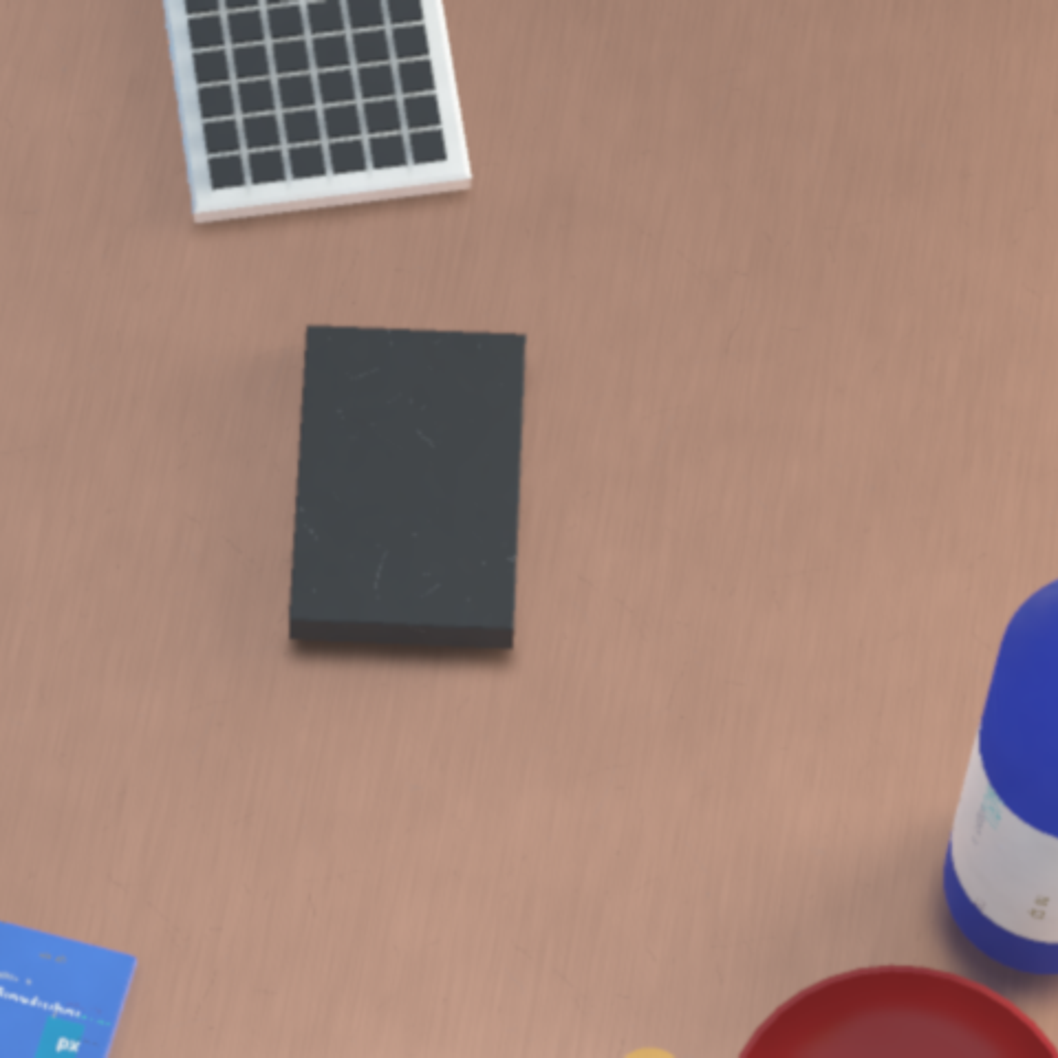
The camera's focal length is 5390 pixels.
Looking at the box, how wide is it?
It's about 0.3 ft across.
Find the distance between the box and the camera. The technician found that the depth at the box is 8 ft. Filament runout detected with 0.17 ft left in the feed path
Depth: 8 ft.
